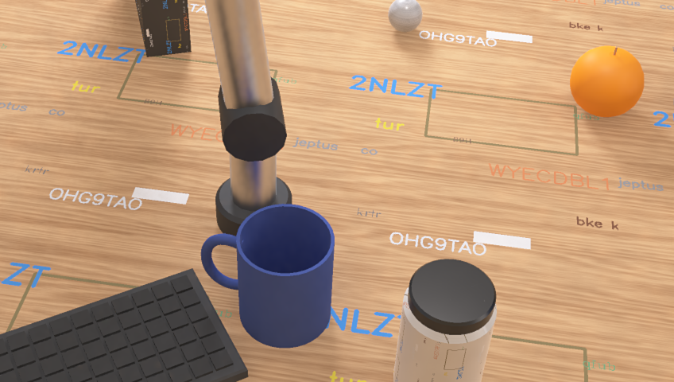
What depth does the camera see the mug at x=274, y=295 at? That's 34.1in.
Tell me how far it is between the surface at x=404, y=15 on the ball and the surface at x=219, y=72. Somewhere around 16.3in.
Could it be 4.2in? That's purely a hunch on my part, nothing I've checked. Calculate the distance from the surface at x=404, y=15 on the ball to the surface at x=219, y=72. Estimated: 16.3in.
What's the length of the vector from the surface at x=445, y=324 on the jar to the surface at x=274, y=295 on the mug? Somewhere around 6.3in.
